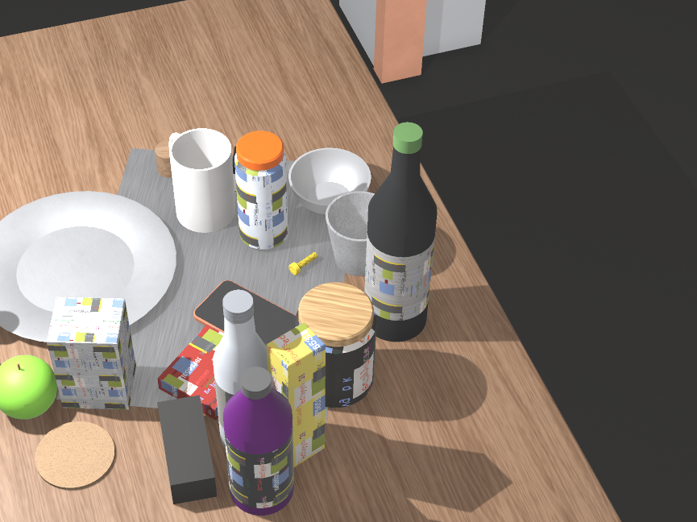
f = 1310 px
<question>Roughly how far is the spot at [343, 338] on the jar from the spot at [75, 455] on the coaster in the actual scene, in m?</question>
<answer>0.3 meters.</answer>
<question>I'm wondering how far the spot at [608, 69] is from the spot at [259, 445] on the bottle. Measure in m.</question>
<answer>2.2 meters.</answer>
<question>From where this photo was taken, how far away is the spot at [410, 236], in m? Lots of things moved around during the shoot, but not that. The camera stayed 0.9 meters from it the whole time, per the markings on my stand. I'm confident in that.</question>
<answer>0.9 meters.</answer>
